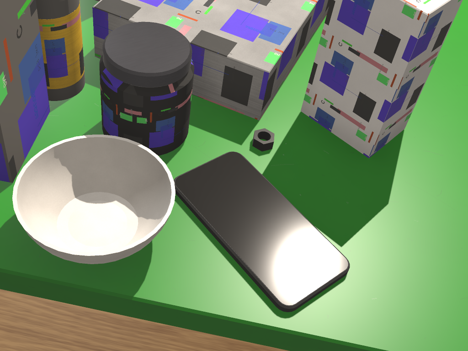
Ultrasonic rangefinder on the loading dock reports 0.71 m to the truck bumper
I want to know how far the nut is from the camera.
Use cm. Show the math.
Actual span ≈ 1.9 cm
Edges: (253, 137), (273, 141)
Apparent span = sqrt((273 - 253)^2 + (141 - 137)^2) = 20 px
Focal length ≈ 620 px
Distance = focal length * actual span / apparent span = 620 * 1.9 / 20 = 58.9 cm
